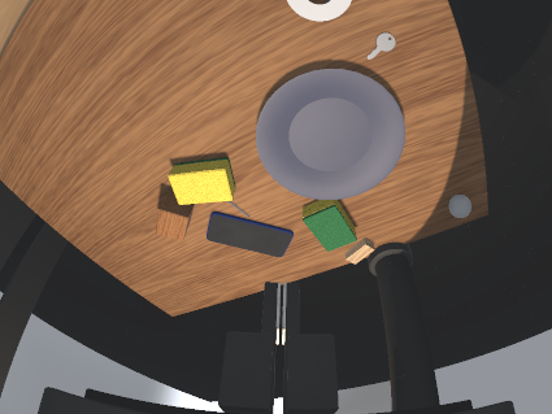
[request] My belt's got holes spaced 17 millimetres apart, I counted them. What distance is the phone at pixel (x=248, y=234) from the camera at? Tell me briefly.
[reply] Approximately 521 millimetres.
